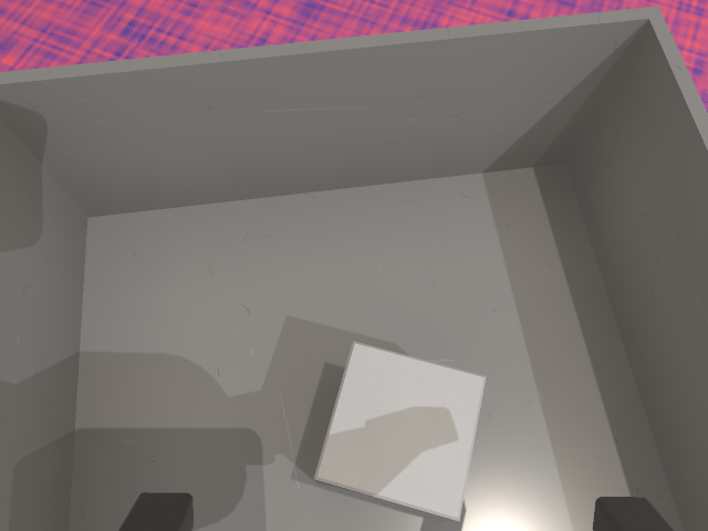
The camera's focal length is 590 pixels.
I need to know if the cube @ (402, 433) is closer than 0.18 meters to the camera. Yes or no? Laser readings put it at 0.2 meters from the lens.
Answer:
no
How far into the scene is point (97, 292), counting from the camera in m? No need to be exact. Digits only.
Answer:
0.27
